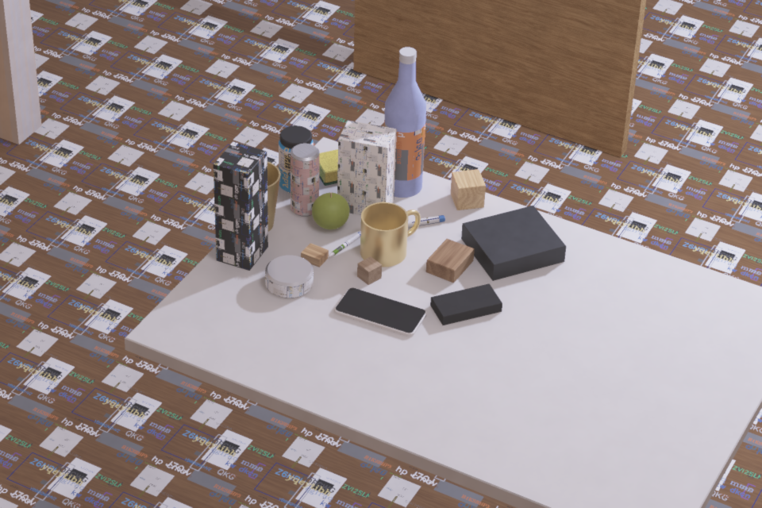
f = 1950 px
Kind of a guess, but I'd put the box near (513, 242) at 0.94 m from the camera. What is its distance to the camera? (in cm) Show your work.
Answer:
Actual size ≈ 15.4 cm
Edge pixels: (474, 252), (554, 231)
Apparent size = √((554 - 474)² + (252 - 231)²) = 83 px
Distance from the camera = focal length · actual size / apparent size = 1950 · 15.4 / 83 = 361.8 cm
